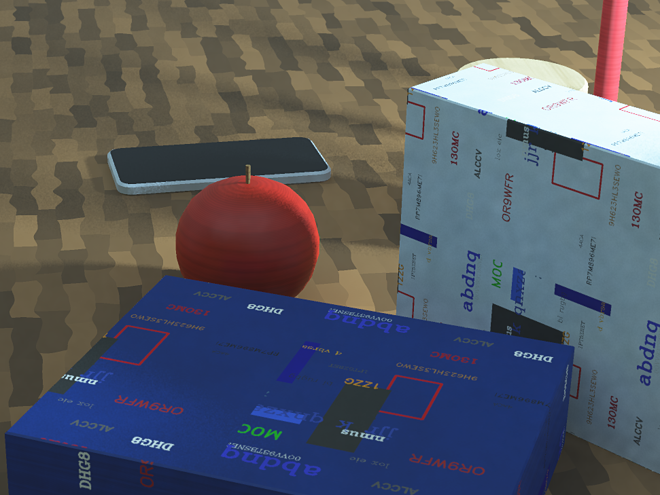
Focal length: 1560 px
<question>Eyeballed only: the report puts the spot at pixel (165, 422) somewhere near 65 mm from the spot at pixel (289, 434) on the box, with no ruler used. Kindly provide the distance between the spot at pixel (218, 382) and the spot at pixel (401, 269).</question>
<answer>154 mm.</answer>
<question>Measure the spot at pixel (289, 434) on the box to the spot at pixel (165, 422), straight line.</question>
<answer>53 mm.</answer>
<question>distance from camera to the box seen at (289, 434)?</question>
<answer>645 mm.</answer>
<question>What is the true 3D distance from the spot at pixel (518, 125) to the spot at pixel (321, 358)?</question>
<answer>141 mm.</answer>
